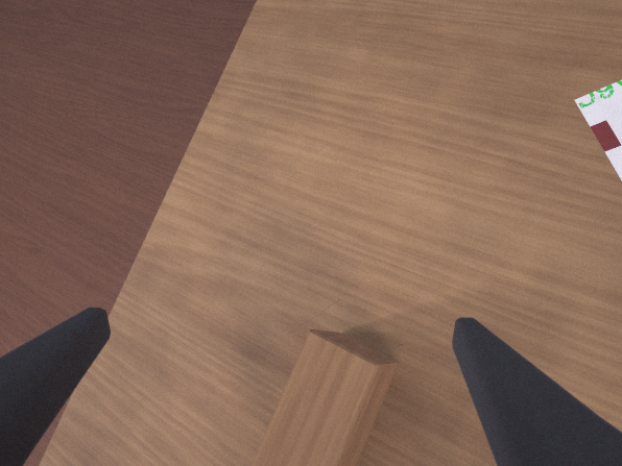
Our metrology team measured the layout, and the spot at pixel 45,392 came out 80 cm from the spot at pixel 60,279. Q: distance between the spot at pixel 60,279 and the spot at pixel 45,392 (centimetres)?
80 cm

